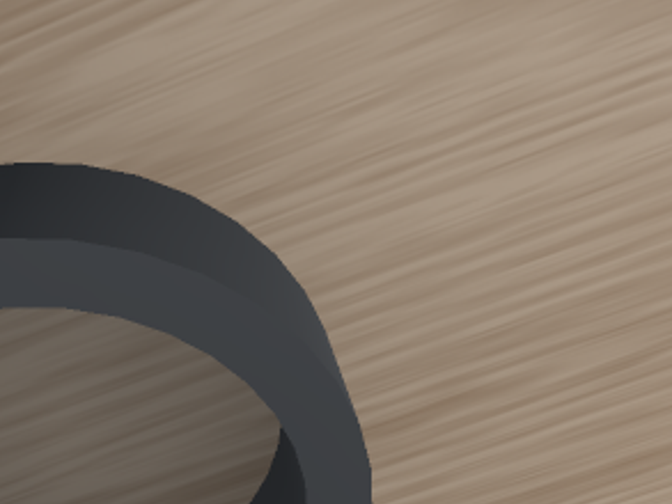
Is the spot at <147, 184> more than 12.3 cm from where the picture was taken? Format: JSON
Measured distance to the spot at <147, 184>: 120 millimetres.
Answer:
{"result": false}
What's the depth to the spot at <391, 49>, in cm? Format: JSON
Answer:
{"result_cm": 12.1}
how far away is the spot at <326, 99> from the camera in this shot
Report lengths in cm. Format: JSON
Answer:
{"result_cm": 12.2}
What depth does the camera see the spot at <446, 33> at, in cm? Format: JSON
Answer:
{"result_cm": 12.2}
